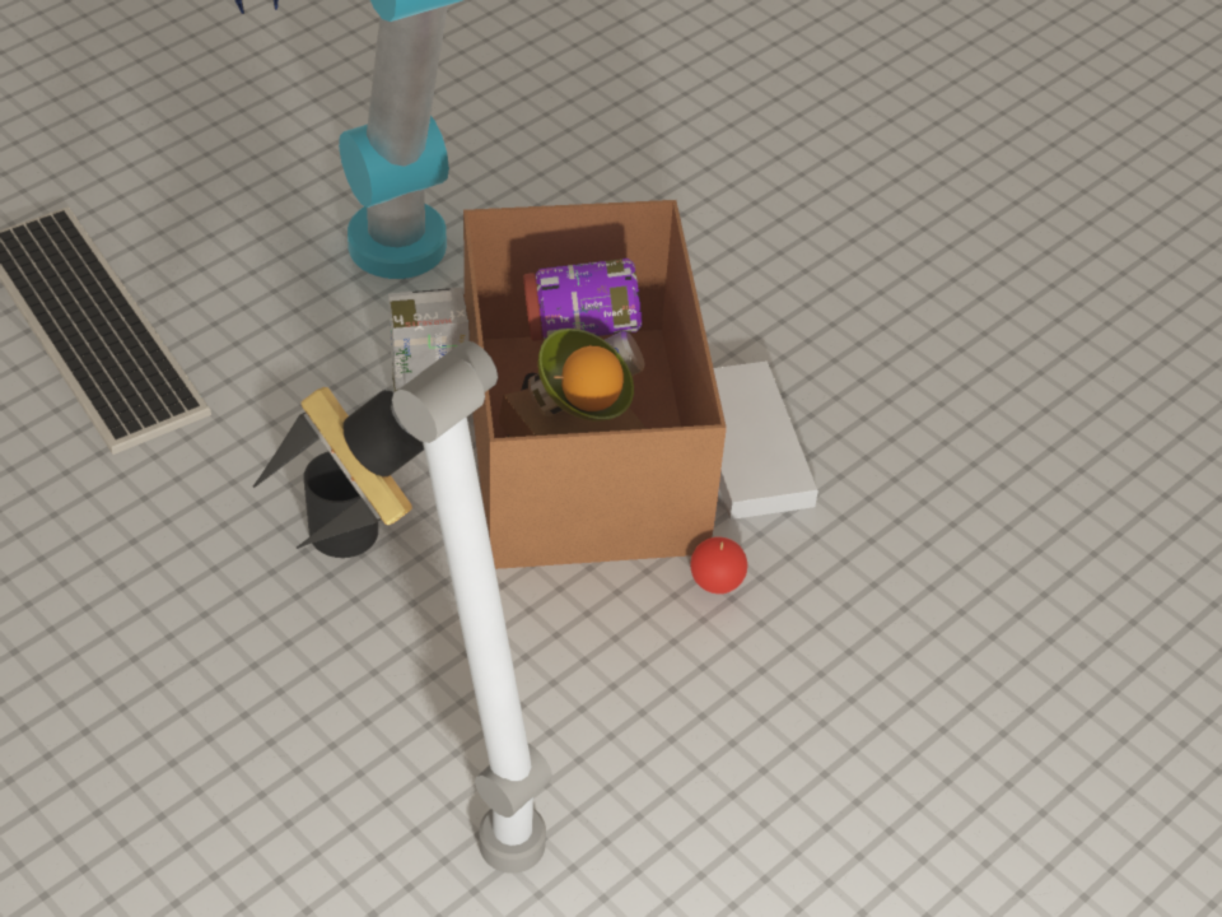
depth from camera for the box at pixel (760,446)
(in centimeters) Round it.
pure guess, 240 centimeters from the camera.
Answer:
Its depth is about 248 centimeters.
